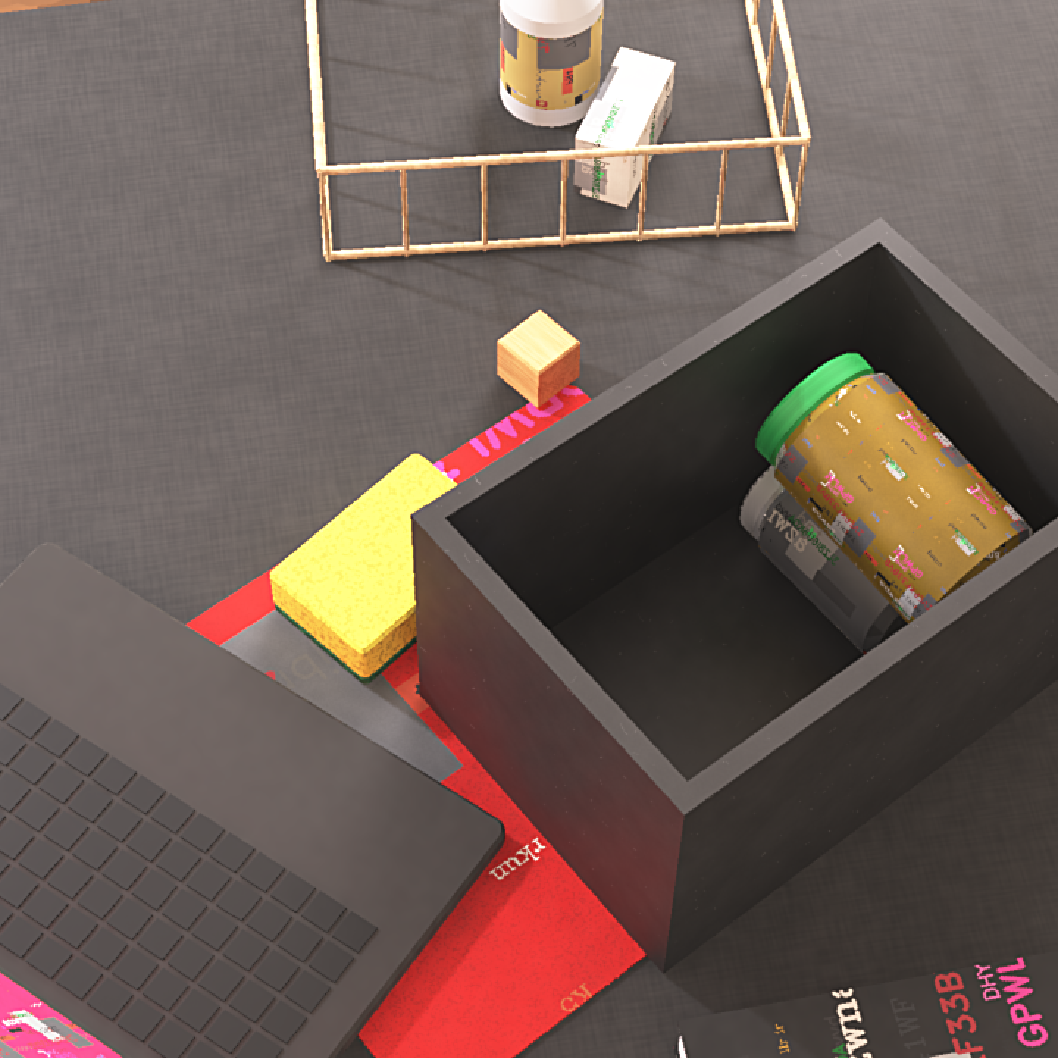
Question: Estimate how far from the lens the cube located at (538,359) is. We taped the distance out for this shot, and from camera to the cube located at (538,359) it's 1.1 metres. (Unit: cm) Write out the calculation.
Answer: Depth = 110.0 cm (as stated)
No estimate is needed, so the answer is 110.0 cm.
